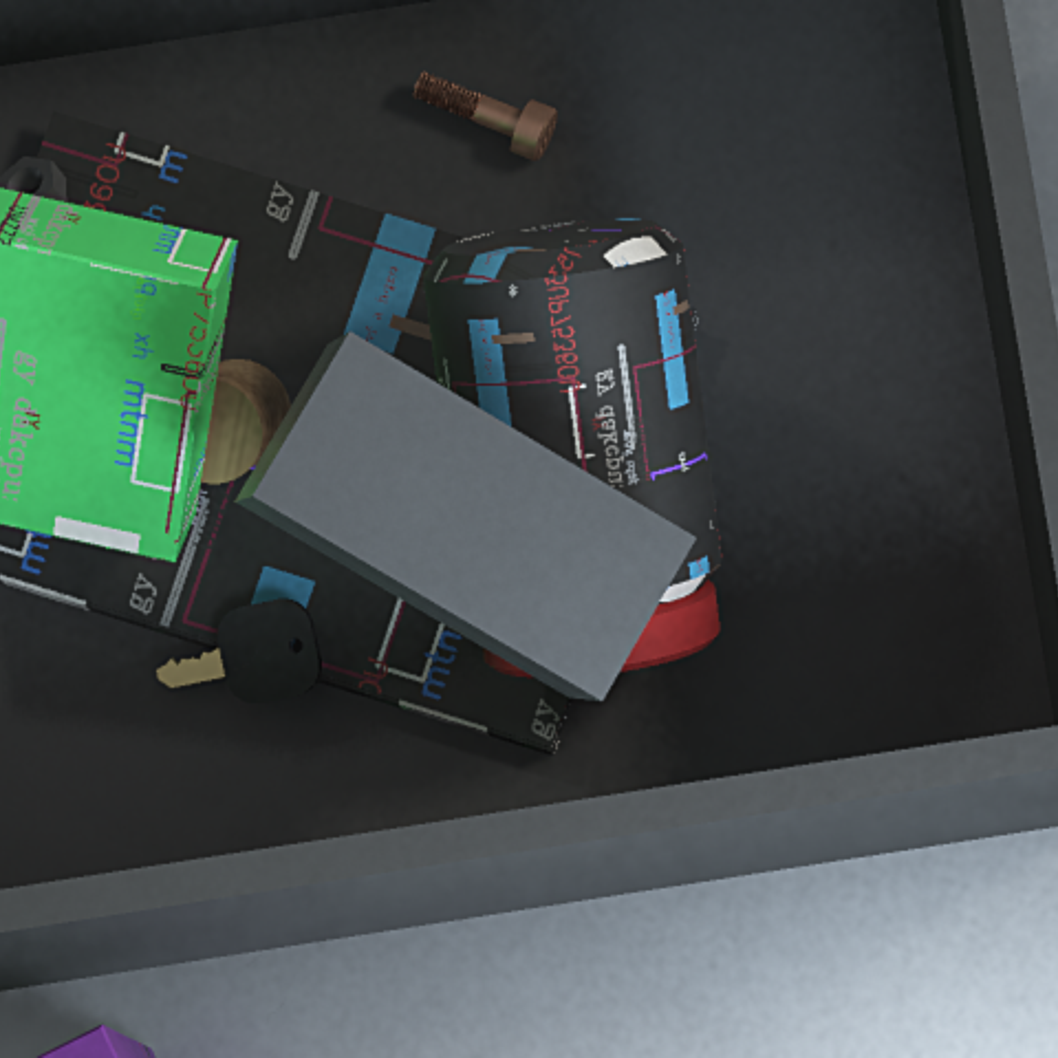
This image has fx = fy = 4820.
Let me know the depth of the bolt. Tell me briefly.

Around 51.1in.

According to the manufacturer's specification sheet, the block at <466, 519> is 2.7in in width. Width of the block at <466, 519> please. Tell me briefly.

Based on your figure, 2.7in.

